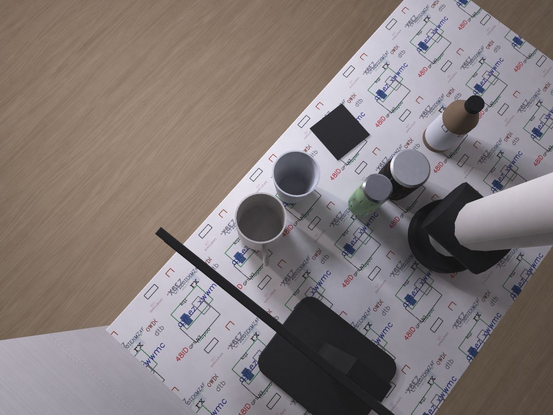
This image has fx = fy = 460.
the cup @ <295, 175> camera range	92.2 cm.
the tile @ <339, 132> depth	94.8 cm.
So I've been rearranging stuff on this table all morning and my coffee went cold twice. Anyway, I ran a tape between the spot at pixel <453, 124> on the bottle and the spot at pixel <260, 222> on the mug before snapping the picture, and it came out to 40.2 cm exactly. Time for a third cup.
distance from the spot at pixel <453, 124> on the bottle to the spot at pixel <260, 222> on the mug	40.2 cm.
